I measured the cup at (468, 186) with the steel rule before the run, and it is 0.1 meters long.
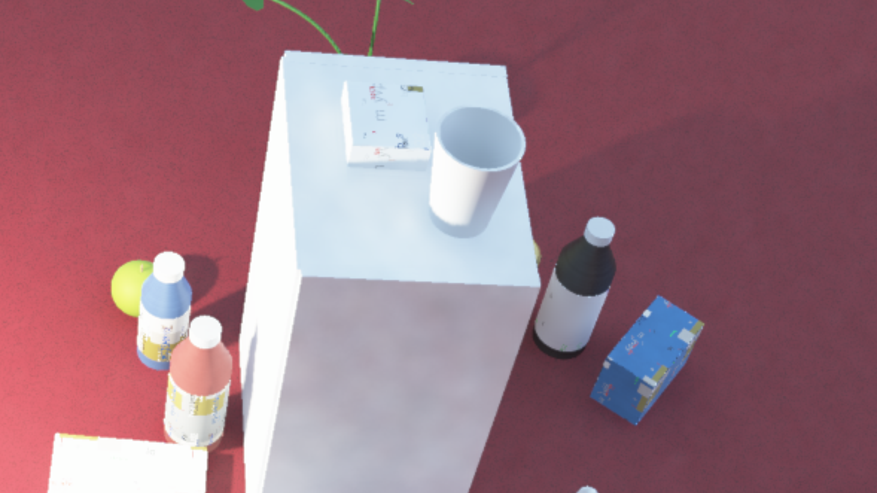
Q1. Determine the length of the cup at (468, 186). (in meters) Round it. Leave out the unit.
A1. 0.1

